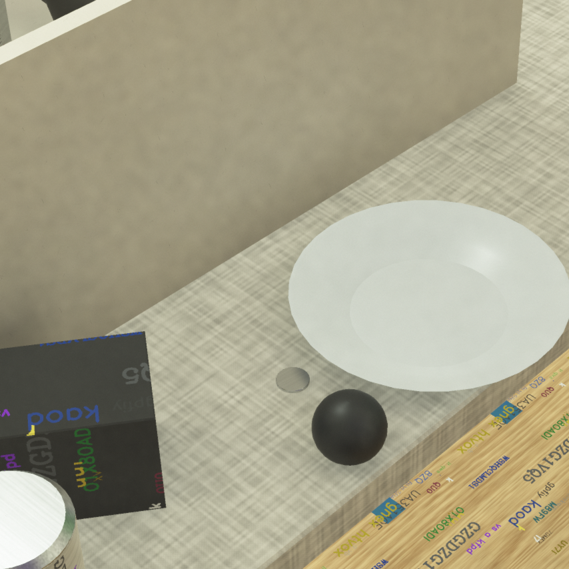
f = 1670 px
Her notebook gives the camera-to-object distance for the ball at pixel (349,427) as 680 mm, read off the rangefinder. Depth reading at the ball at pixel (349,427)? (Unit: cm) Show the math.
Depth = 68.0 cm (given)
No estimate is needed, so the answer is 68.0 cm.
